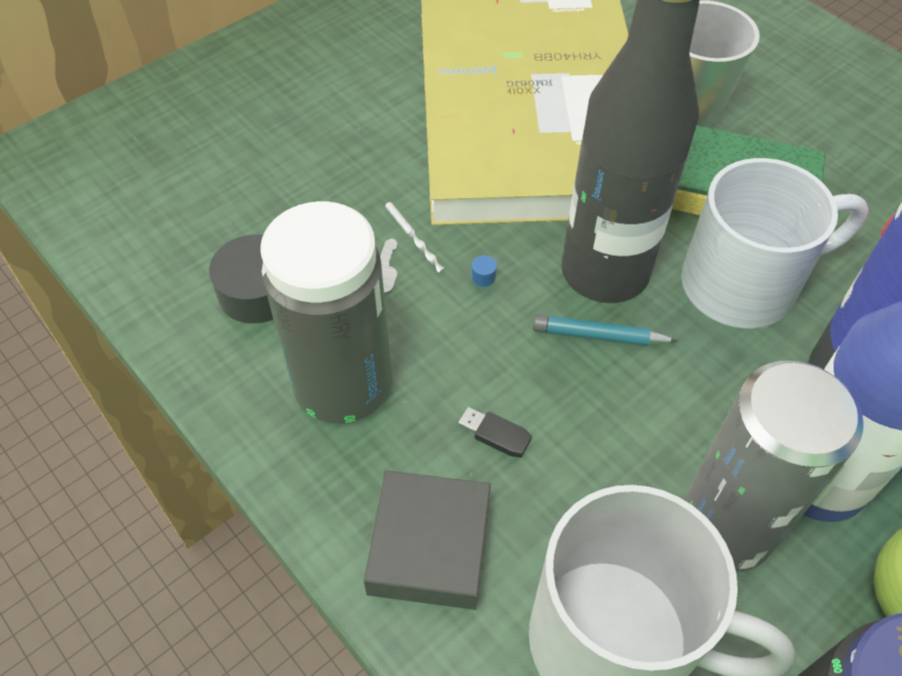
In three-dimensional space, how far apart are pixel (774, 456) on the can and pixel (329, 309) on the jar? 215 mm
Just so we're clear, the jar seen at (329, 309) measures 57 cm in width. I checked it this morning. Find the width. 57 cm can't be right. It looks like about 57 mm.
